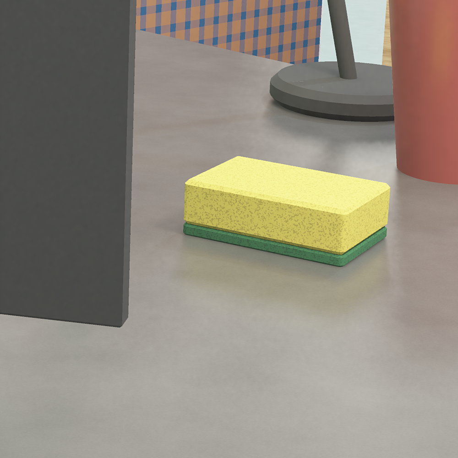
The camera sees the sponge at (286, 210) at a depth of 31.2 inches.
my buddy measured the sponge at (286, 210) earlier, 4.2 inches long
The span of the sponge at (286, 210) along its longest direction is 4.2 inches.
